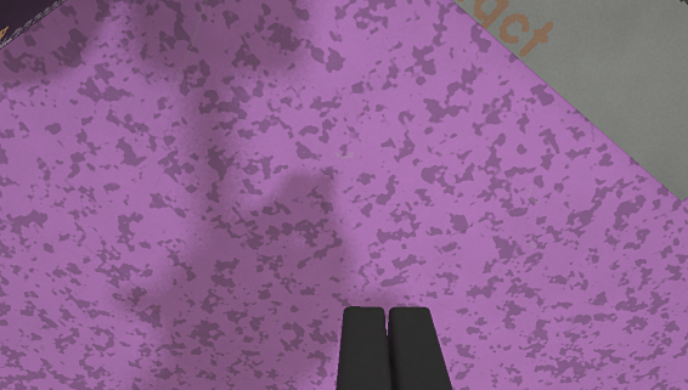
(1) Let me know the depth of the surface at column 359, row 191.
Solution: Its depth is about 0.237 m.
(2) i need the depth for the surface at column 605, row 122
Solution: Somewhere near 0.222 m.
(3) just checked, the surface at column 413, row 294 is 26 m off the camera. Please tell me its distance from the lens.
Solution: It looks closer to 0.26 m, so I'd double-check that 26 m.
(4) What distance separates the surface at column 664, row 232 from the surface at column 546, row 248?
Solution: Around 0.043 m, point to point.
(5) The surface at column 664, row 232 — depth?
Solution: 0.246 m from the camera.
